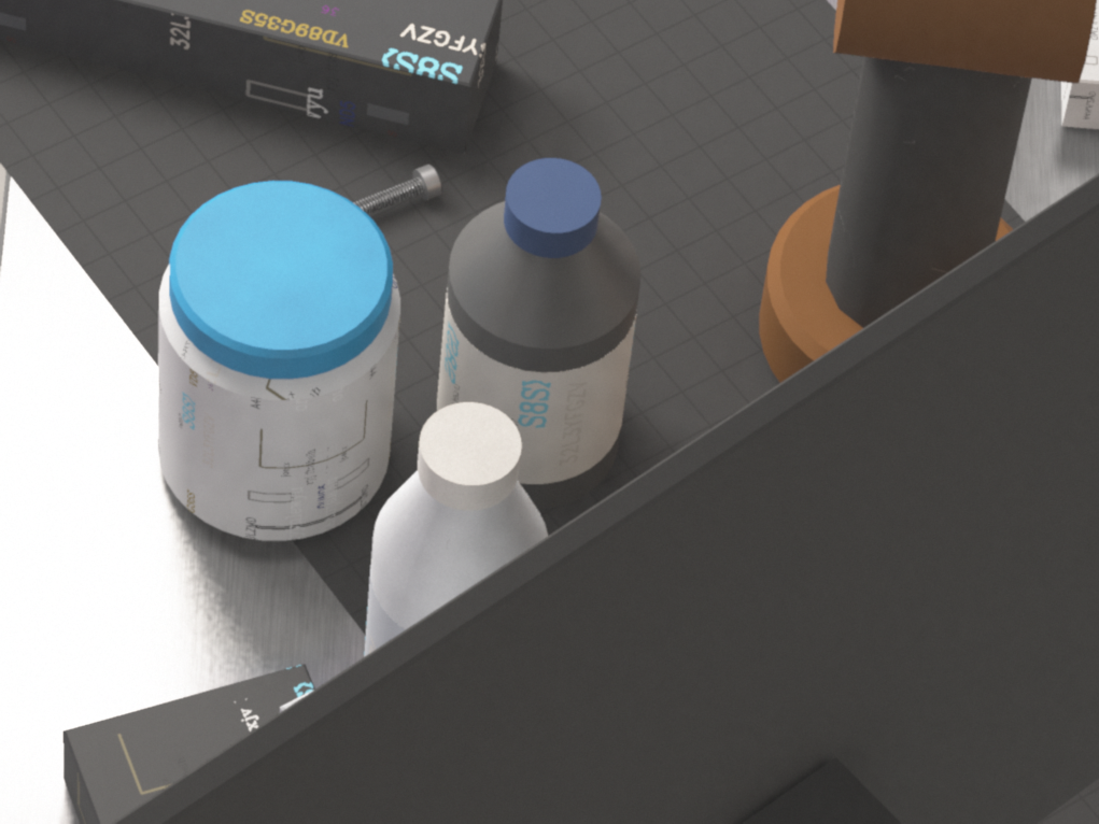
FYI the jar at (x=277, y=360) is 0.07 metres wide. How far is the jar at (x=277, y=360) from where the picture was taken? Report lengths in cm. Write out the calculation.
Real span ≈ 7.0 cm, as given
Endpoints: (159, 357), (395, 364)
Apparent span = √((395 − 159)² + (364 − 357)²) = 236 px
Focal length ≈ 5190 px
Distance from the camera = focal length × real span / apparent span = 5190 × 7.0 / 236 = 153.9 cm
